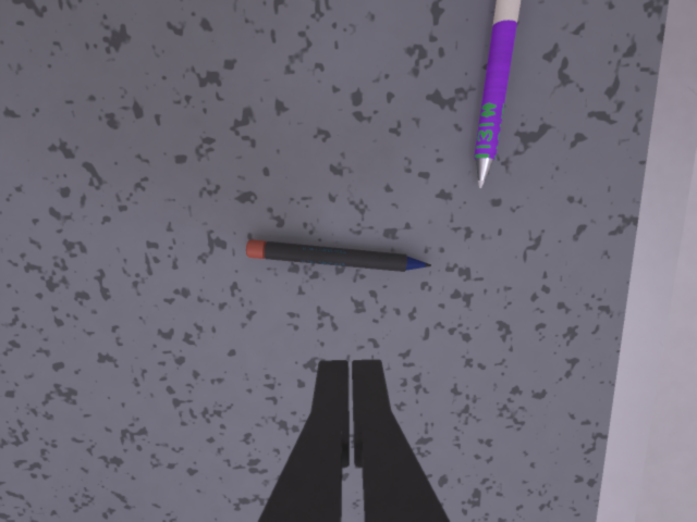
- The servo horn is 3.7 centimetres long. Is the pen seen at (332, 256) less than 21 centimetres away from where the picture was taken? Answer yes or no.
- Yes
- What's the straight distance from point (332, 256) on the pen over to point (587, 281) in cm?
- 14 centimetres
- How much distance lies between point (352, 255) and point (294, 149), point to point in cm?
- 6 centimetres
